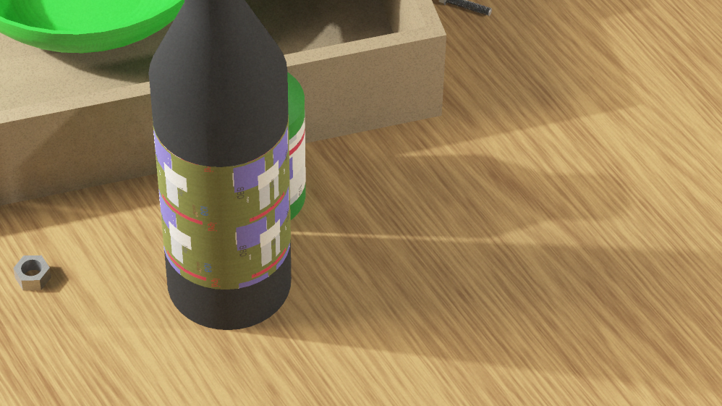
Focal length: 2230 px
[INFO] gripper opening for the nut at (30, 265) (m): 0.02
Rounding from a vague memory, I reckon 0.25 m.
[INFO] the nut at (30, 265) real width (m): 0.02
